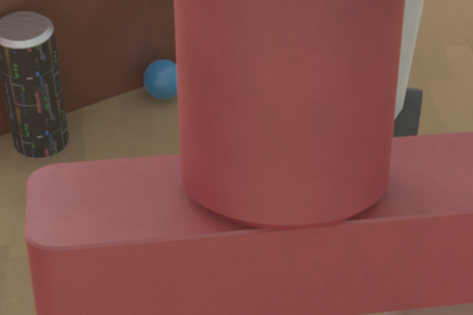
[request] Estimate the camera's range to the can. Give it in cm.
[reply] 83 centimetres.
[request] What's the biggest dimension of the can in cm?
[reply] 13.8 centimetres.
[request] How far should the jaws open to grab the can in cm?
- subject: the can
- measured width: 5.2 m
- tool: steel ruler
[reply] 5.2 m can't be right. It looks like about 5.2 centimetres.
